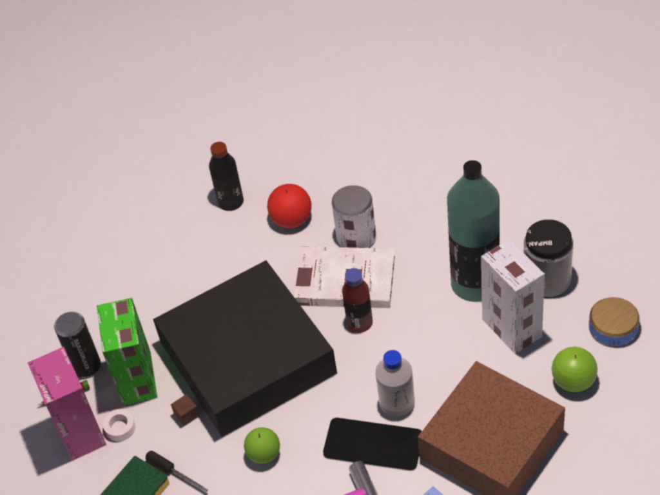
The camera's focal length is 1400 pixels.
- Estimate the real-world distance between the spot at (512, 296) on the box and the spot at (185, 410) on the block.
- 0.58 meters
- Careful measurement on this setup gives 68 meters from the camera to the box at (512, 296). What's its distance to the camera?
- That 68 meters doesn't fit this picture. I'd estimate 2.3 meters.
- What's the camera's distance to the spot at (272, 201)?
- 2.6 meters
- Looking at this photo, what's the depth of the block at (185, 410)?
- 2.37 meters
